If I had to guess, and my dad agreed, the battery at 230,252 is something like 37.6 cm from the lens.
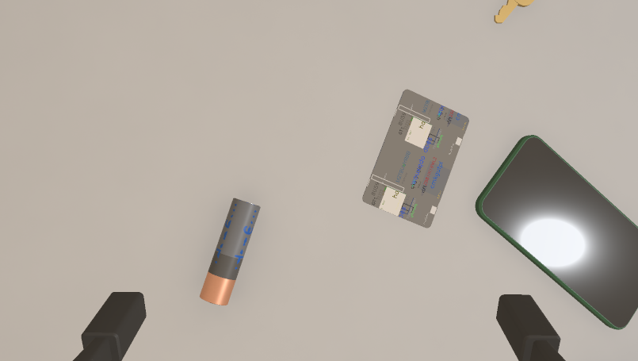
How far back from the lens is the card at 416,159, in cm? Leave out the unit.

34.3

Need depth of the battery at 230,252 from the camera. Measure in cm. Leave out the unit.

29.9

